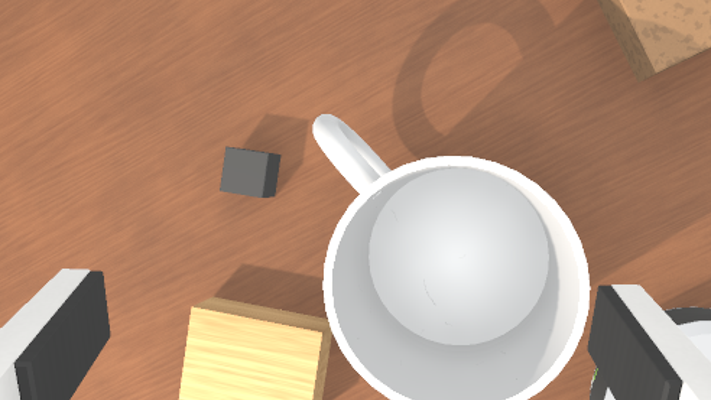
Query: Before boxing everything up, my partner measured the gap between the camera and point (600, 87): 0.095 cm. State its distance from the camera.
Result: 0.095 cm can't be right. It looks like about 28.9 cm.
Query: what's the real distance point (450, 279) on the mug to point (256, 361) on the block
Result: 9.4 cm
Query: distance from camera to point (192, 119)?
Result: 32.2 cm
